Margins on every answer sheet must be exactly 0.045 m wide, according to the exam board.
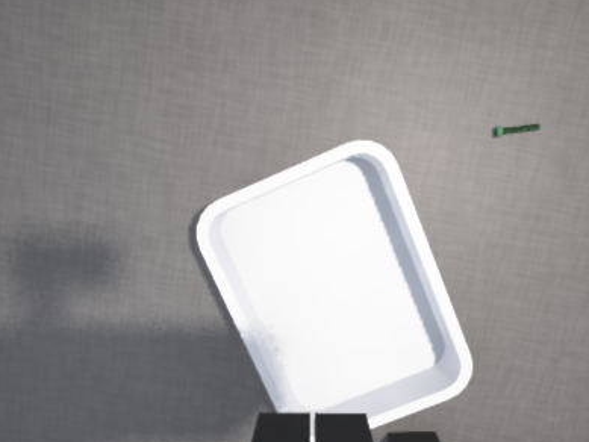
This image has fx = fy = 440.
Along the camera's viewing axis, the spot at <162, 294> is 0.357 m out.
